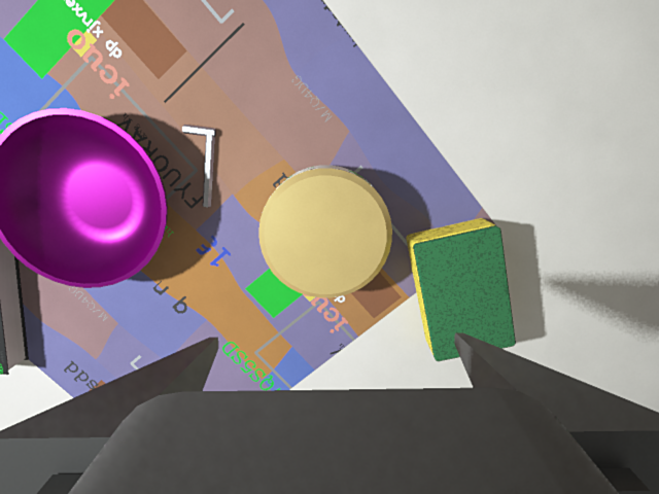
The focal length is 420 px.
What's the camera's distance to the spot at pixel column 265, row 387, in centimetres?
33 centimetres
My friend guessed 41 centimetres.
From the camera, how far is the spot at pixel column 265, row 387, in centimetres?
33 centimetres
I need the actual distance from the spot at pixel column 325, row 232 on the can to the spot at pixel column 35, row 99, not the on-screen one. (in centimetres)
21 centimetres
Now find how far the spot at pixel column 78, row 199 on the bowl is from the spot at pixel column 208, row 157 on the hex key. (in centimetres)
9.6 centimetres
